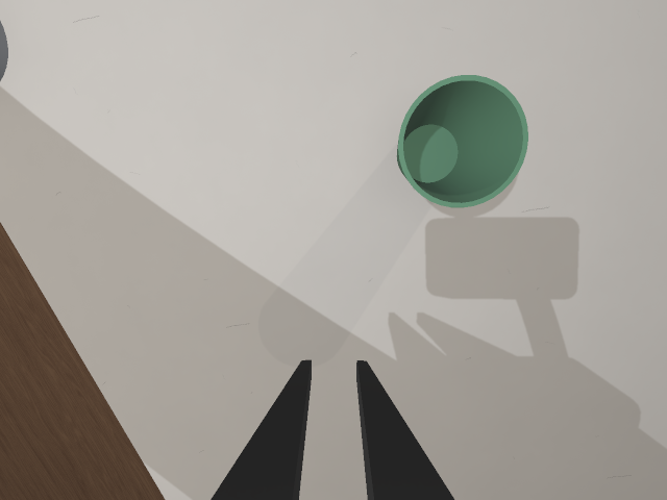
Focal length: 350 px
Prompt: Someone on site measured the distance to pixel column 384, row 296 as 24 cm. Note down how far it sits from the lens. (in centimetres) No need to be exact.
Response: 24 cm.

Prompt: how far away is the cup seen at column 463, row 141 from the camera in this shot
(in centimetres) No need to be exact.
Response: Around 21 cm.

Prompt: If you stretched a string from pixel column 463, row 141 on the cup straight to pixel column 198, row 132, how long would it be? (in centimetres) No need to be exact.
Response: Around 16 cm.

